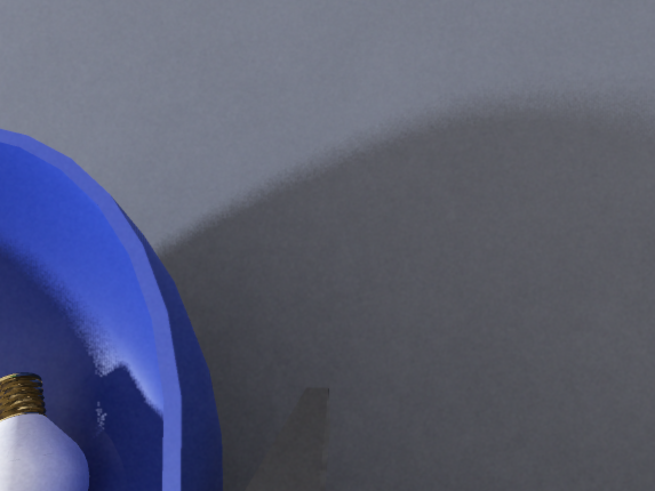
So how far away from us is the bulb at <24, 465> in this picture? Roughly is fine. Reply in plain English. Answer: That's 15 cm.
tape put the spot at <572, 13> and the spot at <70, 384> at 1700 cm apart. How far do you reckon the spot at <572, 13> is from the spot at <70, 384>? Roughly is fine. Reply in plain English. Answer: 1700 cm can't be right. It looks like about 18 cm.
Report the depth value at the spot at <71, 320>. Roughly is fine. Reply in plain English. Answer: About 18 cm.
